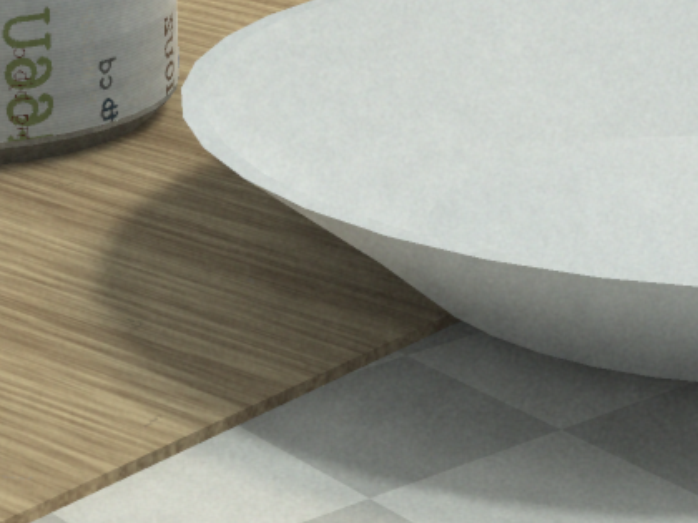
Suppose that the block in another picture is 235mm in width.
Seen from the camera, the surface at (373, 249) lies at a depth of 302mm.
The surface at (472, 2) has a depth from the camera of 400mm.
